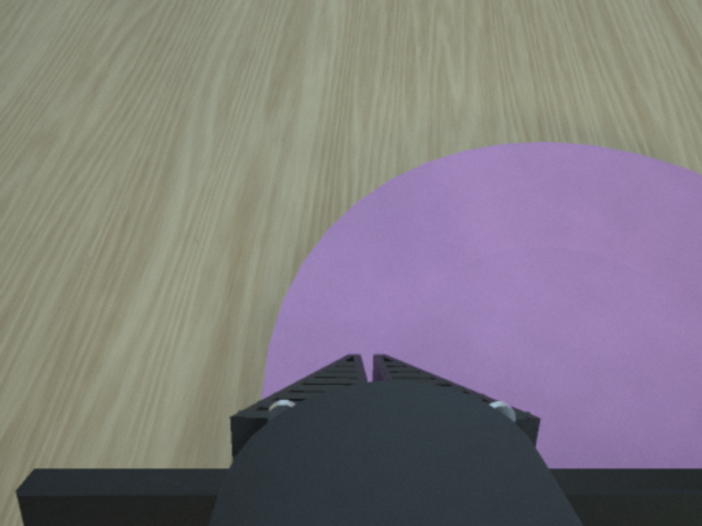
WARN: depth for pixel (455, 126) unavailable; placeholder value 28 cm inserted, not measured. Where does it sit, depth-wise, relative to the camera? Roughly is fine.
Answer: About 23 cm
